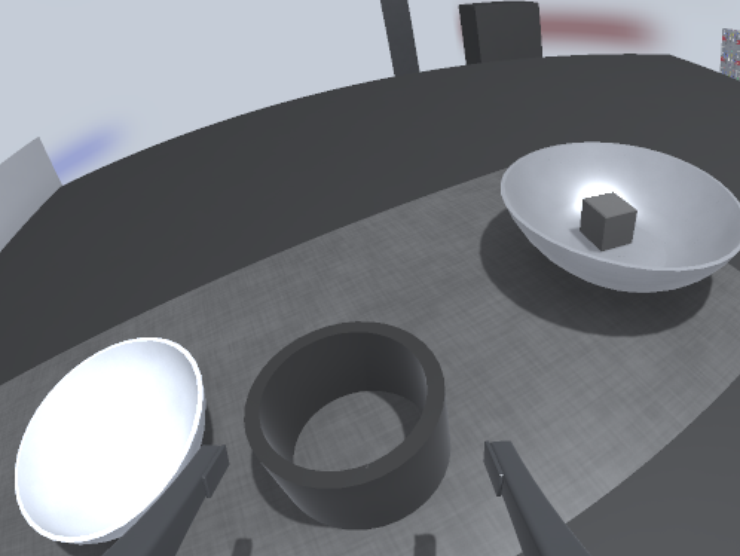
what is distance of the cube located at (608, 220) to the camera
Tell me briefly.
Approximately 11 inches.
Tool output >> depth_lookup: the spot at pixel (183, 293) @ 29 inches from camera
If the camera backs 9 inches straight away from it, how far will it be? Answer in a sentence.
That would be 38 inches.
